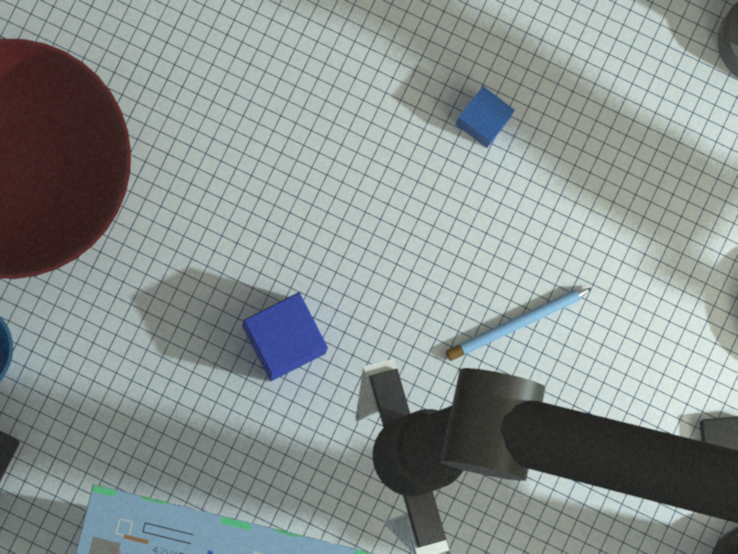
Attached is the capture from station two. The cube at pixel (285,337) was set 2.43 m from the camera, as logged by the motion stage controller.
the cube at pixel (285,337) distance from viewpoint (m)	2.43
